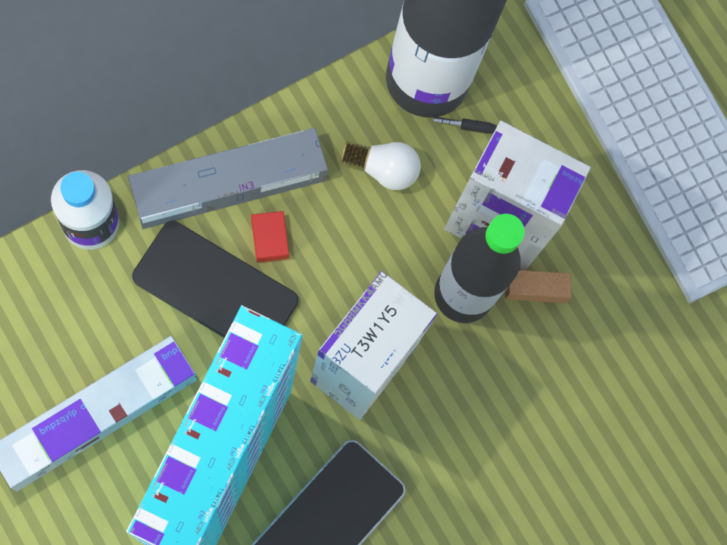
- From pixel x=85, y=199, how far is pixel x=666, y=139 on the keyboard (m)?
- It comes to 0.59 metres.
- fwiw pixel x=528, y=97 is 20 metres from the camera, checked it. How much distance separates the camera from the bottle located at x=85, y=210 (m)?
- Estimated at 1.26 metres.
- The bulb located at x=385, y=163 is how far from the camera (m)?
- 1.35 metres from the camera.
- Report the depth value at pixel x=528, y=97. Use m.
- 20 metres can't be right. It looks like about 1.42 metres.
